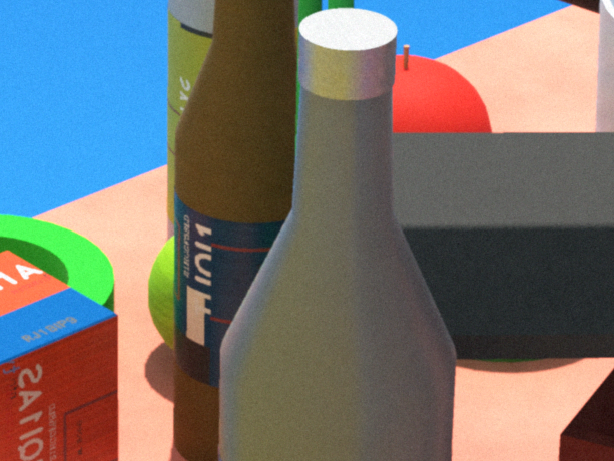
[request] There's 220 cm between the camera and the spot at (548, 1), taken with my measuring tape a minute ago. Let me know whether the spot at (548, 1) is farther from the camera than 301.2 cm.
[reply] no
